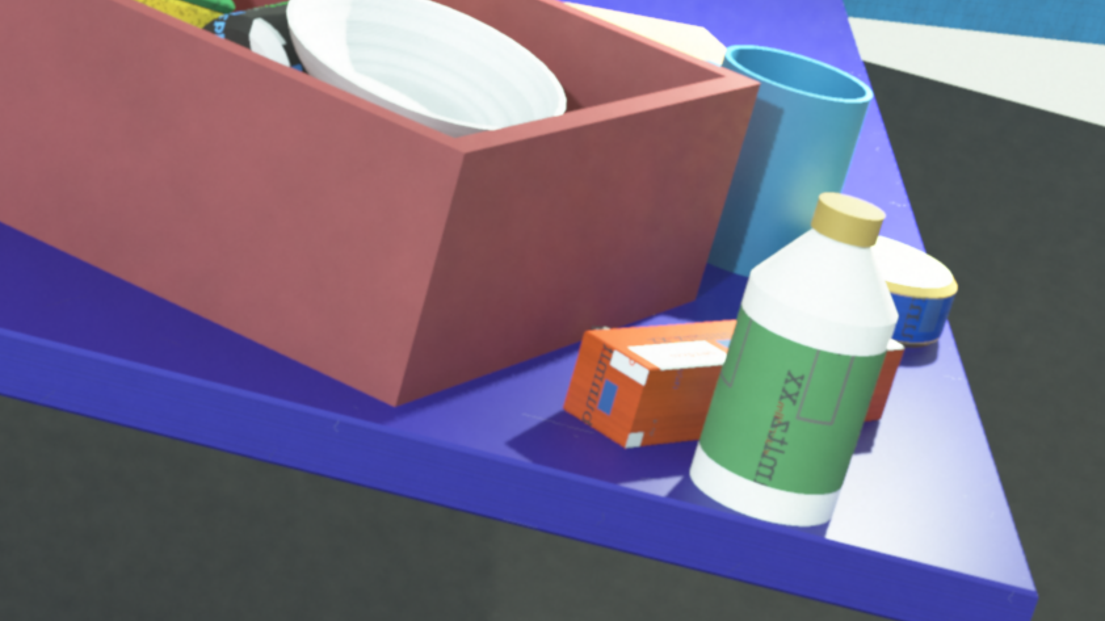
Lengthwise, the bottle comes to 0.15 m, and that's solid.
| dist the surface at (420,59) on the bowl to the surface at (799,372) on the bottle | 0.33 m. |
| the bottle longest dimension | 0.15 m. |
